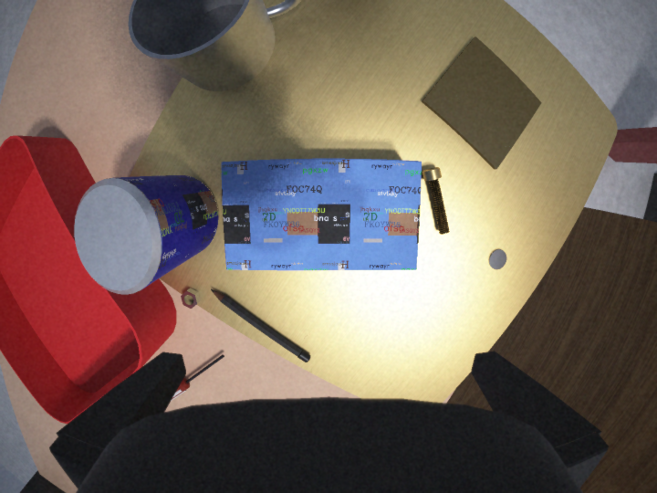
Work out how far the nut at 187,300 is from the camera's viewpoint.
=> 28.2 cm
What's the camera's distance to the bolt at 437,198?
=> 25.3 cm
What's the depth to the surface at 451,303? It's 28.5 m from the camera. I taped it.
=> About 28.5 cm, going by the photo. Is 28.5 m a typo?
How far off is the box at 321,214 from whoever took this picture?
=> 21.6 cm
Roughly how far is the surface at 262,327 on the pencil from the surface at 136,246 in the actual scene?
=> 15.1 cm
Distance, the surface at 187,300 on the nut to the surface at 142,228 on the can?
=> 14.1 cm
